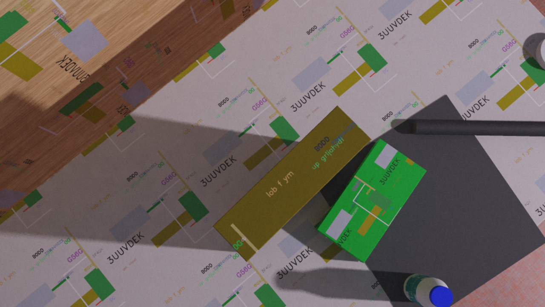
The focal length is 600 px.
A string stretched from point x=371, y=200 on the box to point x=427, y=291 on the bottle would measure 6.7 inches.
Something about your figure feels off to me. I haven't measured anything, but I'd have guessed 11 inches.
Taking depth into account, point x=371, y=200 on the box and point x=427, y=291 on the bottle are 6.7 inches apart.
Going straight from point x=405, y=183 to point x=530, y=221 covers 8.9 inches.
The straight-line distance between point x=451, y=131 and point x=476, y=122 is 1.7 inches.
